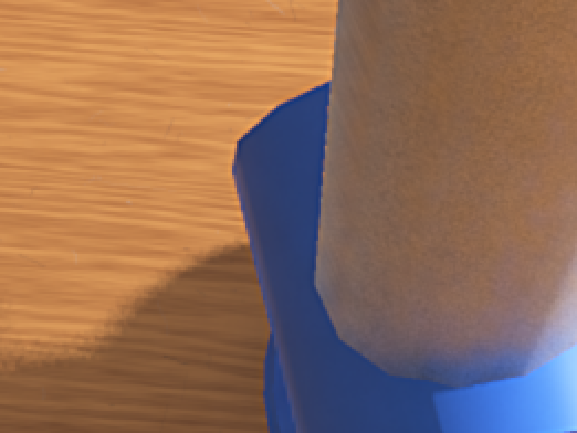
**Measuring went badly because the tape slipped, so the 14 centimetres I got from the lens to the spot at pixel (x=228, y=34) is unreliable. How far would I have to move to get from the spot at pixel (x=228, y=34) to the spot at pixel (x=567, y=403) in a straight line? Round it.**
About 29 centimetres

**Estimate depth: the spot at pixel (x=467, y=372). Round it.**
About 57 centimetres

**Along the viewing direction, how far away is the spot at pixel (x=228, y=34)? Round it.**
About 82 centimetres

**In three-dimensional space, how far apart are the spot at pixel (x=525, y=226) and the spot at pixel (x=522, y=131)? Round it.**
About 5 centimetres

